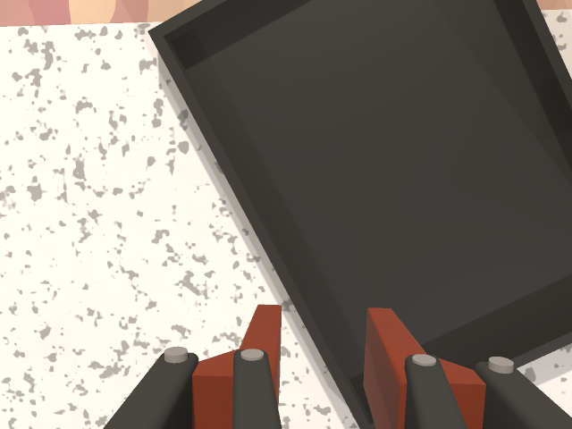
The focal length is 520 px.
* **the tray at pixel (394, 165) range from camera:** 257mm
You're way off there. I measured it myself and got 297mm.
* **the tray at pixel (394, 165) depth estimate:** 297mm
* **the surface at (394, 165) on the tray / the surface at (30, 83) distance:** 218mm
